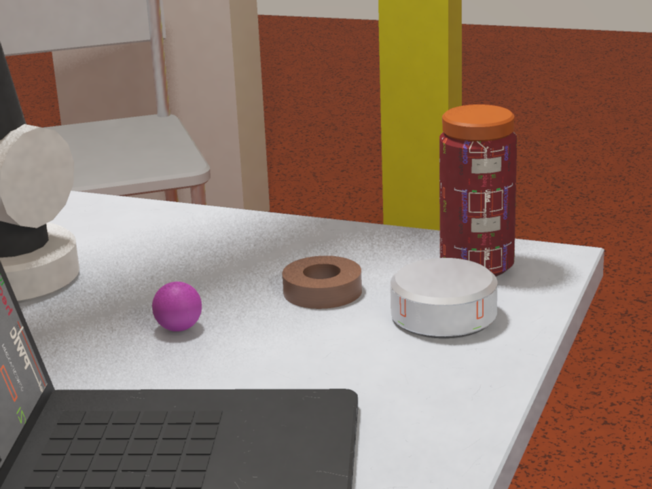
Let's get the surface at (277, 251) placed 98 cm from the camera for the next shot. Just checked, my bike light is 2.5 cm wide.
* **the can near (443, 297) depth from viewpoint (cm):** 94
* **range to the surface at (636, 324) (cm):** 265
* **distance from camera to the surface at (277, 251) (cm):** 113
